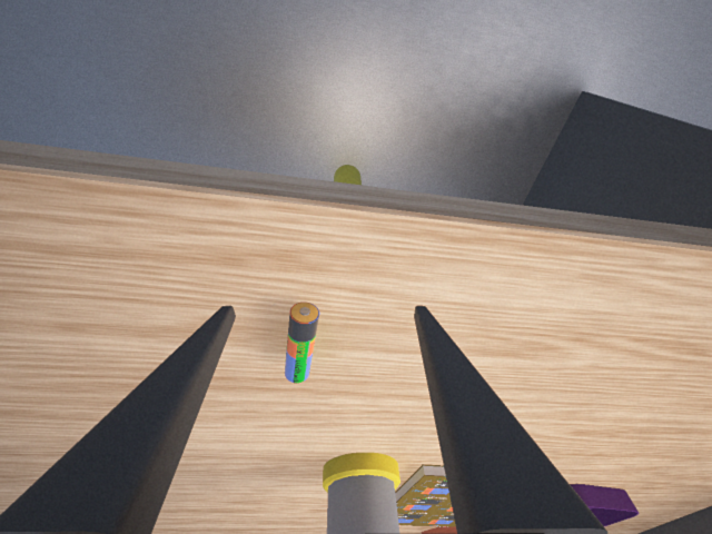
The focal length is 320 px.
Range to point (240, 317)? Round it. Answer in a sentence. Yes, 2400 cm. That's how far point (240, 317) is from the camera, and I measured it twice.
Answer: Roughly 21 cm. The 2400 cm figure must have the wrong number or unit.
